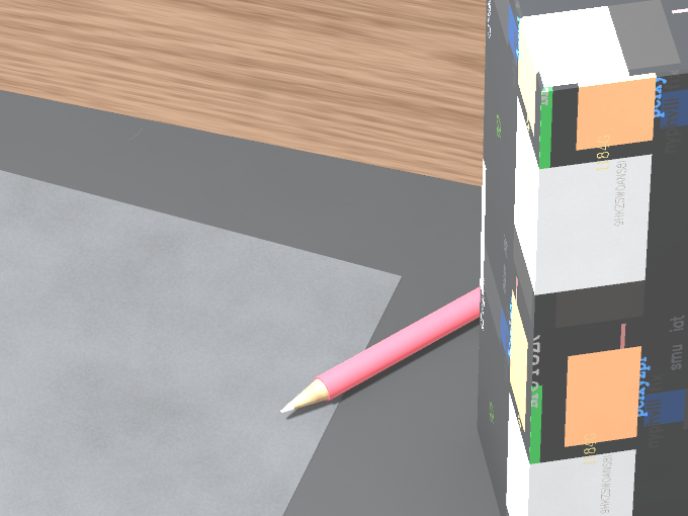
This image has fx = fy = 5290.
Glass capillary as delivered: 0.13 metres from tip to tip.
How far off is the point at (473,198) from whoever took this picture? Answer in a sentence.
Its depth is about 1.58 metres.
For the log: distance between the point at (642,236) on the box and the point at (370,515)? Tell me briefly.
Just about 0.16 metres.
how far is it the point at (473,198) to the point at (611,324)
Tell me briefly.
Somewhere around 0.19 metres.
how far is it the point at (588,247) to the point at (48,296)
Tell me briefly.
About 0.24 metres apart.
